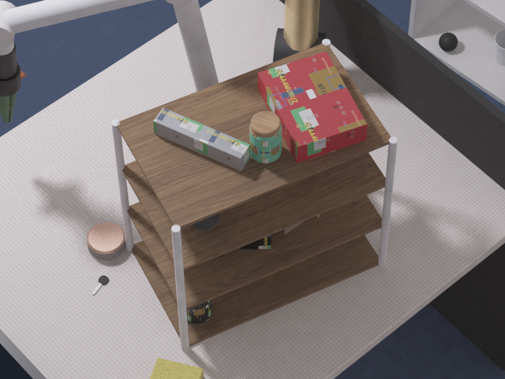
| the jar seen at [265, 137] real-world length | 0.11m |
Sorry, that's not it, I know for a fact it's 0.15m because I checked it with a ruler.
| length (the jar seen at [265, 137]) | 0.15m |
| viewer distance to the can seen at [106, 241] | 5.34m |
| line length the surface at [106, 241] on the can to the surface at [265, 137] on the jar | 0.87m |
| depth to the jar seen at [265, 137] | 4.71m |
